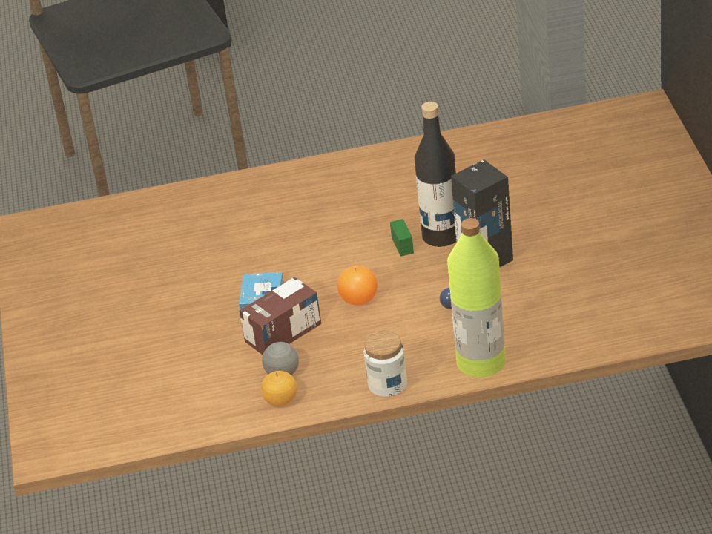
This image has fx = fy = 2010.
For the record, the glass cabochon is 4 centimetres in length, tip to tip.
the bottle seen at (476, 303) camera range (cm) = 345
